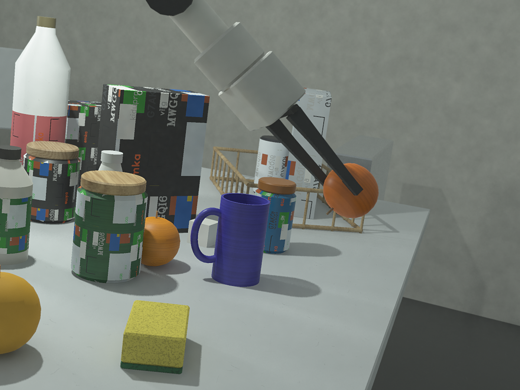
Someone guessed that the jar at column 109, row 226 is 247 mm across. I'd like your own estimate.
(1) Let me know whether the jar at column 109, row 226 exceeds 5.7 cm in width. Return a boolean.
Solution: true
